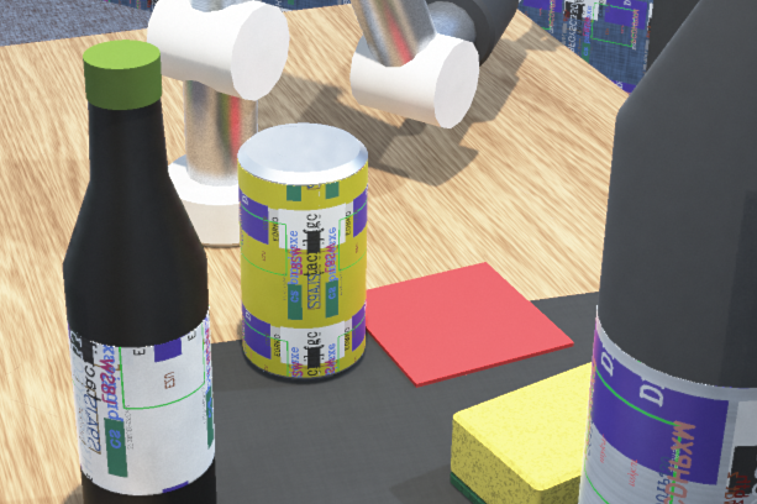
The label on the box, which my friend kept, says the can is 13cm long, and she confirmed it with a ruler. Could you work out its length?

You said it's 13cm.

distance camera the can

It's 74.6cm away.

